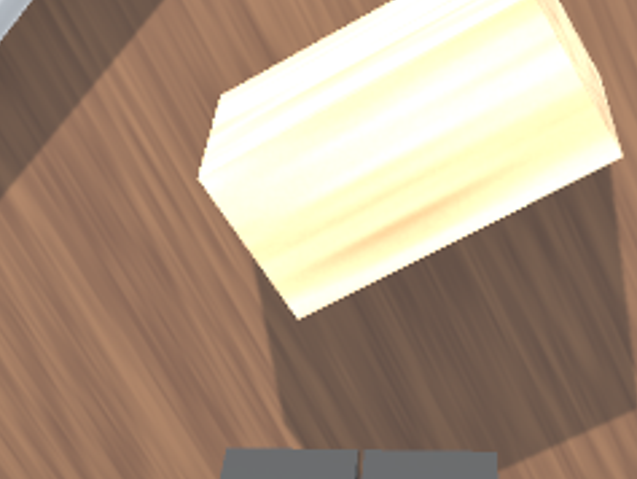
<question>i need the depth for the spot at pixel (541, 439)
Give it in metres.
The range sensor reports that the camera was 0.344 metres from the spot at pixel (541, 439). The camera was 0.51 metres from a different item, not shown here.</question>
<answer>0.344 metres</answer>
